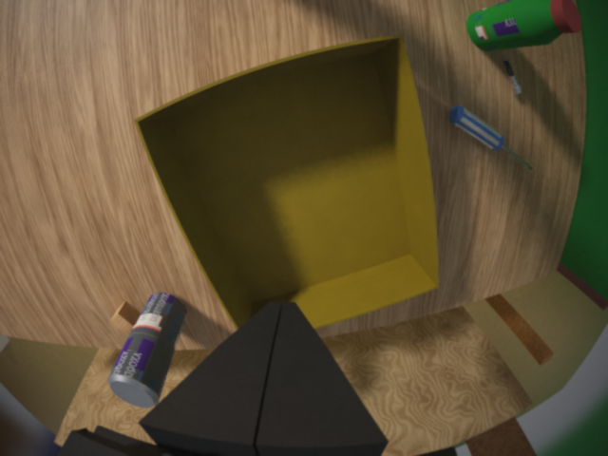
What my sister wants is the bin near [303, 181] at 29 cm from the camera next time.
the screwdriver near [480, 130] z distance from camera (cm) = 23
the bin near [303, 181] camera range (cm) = 26
